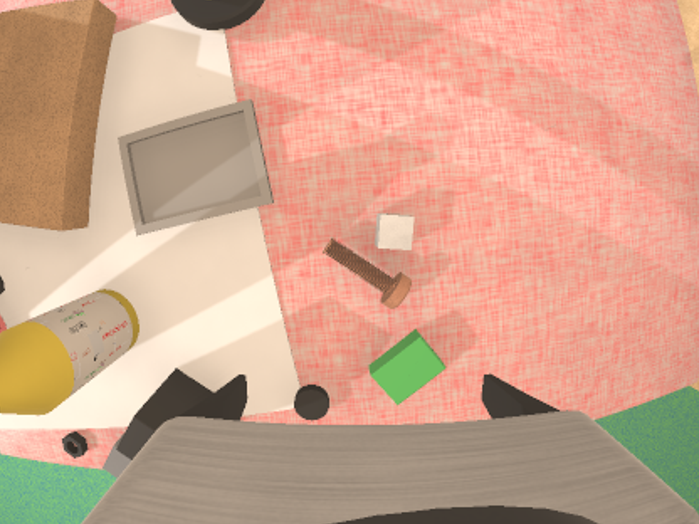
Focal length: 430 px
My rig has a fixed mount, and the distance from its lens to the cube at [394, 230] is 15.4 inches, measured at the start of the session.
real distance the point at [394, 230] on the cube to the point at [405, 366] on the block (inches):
5.3
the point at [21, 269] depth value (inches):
16.1
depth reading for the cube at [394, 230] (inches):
15.4
